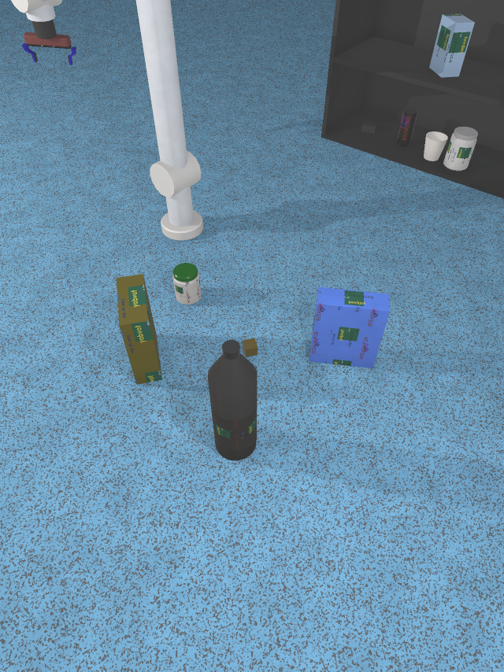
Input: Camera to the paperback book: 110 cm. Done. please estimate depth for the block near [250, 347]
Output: about 117.3 cm
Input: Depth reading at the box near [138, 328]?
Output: about 100.6 cm
